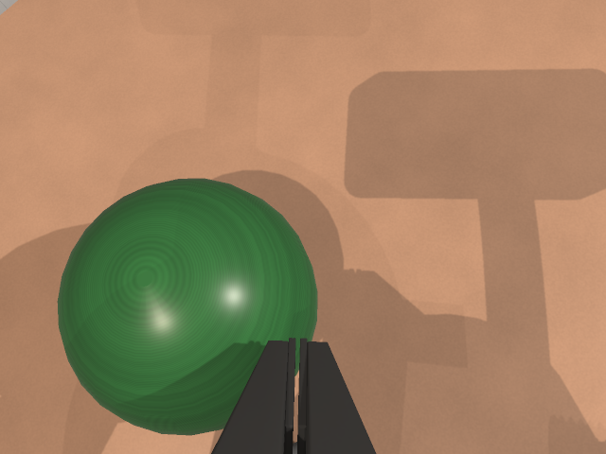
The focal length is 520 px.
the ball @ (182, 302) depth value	10.8cm
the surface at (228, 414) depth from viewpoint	12cm
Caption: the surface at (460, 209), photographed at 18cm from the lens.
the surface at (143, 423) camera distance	12.4cm
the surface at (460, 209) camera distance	18cm
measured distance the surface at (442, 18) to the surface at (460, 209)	7.8cm
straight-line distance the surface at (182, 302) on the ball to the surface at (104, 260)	2.1cm
